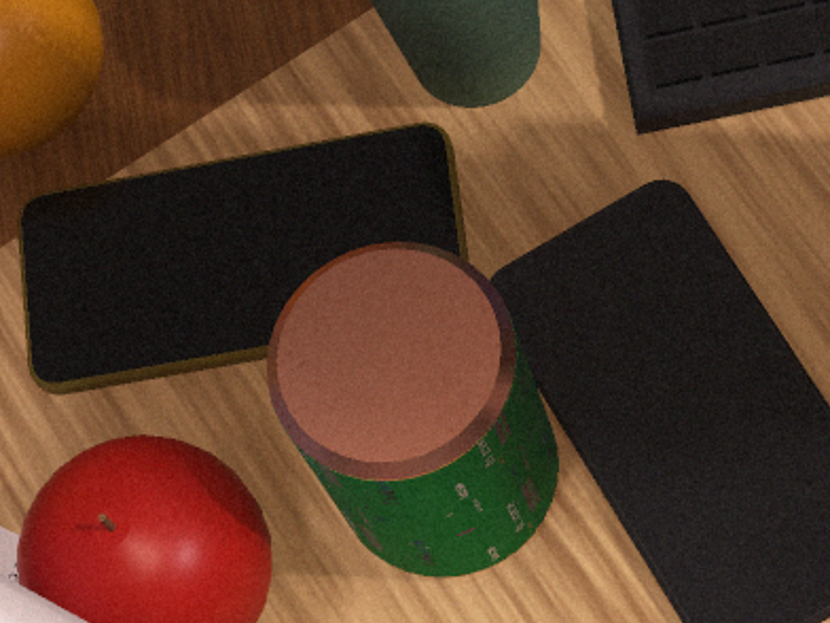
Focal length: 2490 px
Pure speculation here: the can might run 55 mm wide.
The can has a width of 70 mm.
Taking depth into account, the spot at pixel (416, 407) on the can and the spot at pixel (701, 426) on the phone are 130 mm apart.
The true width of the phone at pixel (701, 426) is 77 mm.
